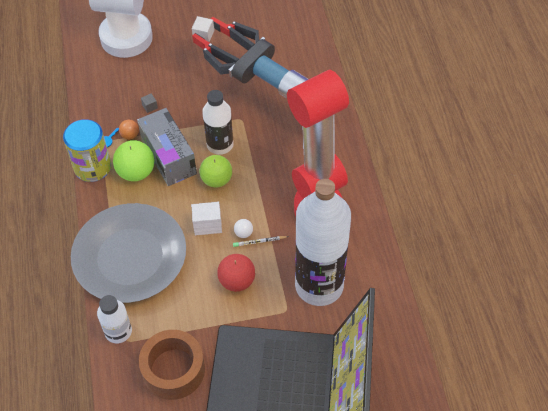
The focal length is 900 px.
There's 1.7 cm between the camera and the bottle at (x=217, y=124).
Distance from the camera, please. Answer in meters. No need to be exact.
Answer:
It looks closer to 1.7 metres, so I'd double-check that 1.7 cm.
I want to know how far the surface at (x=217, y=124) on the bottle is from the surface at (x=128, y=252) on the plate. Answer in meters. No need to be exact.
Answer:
approx. 0.3 metres
